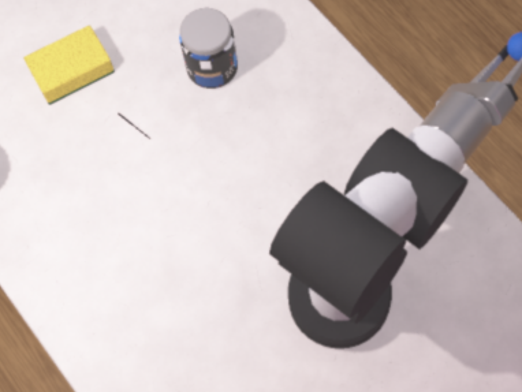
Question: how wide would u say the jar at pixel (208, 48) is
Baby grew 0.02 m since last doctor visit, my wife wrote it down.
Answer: Around 0.07 m

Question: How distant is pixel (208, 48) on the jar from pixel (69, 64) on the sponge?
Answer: Around 0.21 m

